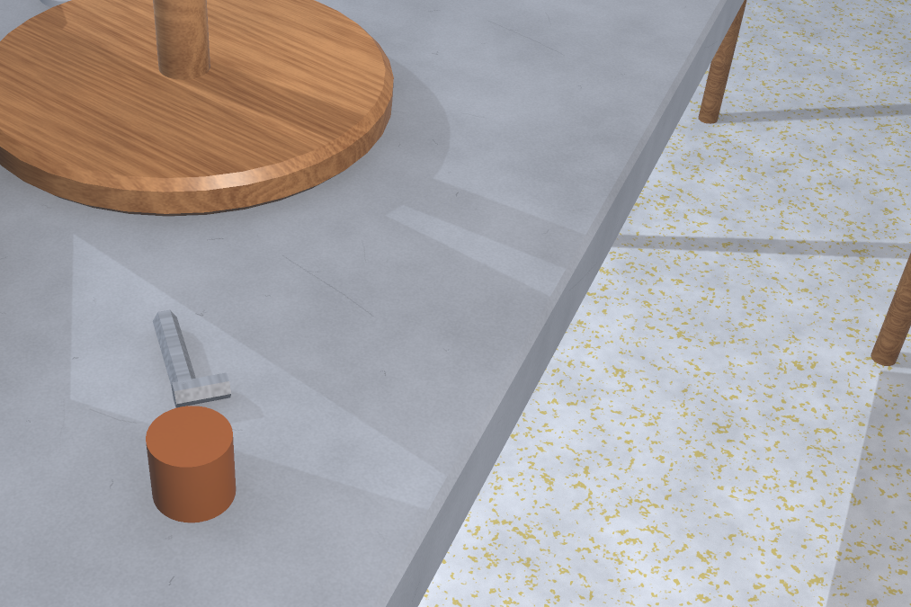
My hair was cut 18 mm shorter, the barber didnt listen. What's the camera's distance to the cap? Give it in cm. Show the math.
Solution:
Real size ≈ 1.9 cm
Edges: (149, 466), (234, 461)
Size in pixels = √((234 − 149)² + (466 − 461)²) = 85 px
Focal length ≈ 1250 px
Depth = focal length × real size / size in pixels = 1250 × 1.9 / 85 = 27.9 cm
